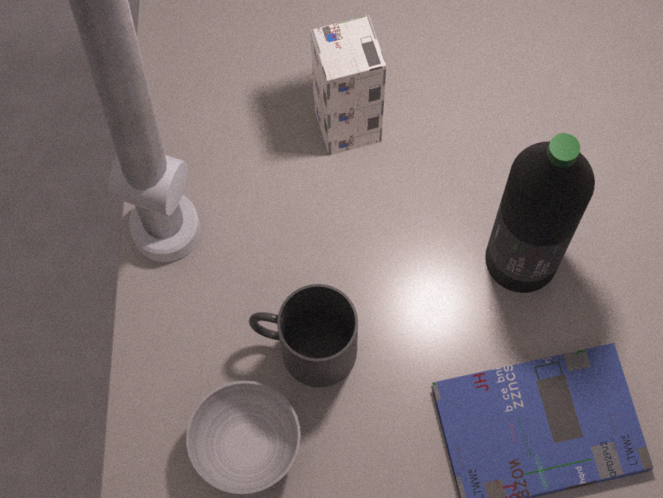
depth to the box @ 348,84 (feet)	4.5
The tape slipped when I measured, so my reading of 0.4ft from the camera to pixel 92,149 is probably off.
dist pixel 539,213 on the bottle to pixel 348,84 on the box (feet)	0.9
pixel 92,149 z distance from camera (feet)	8.4
